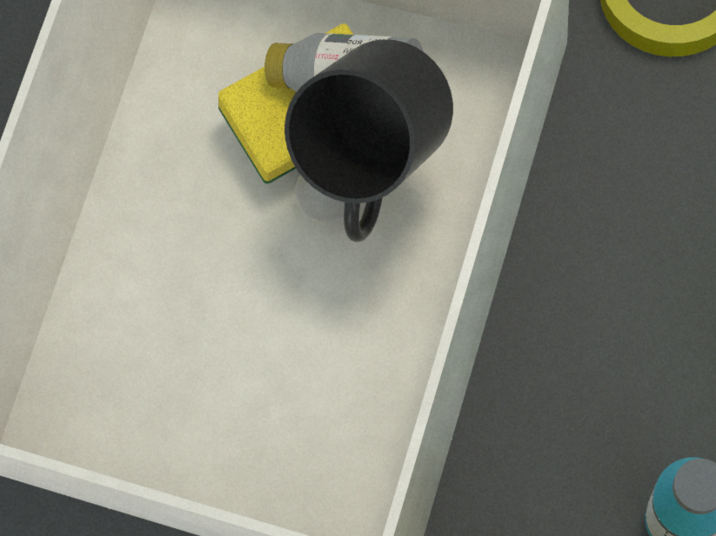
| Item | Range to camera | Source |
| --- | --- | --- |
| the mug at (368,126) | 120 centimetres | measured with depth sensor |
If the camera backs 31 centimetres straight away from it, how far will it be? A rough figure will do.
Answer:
151 centimetres
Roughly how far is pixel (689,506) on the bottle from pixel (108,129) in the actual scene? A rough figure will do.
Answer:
52 centimetres
